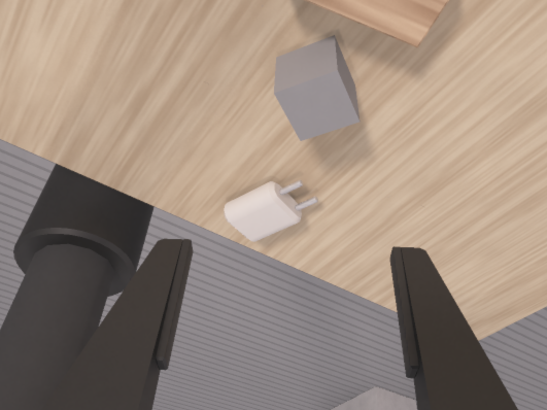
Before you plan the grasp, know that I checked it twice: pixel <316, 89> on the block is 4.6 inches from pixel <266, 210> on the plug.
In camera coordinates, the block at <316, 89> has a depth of 10.3 inches.
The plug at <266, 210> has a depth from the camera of 14.1 inches.
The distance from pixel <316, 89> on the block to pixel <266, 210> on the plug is 4.6 inches.
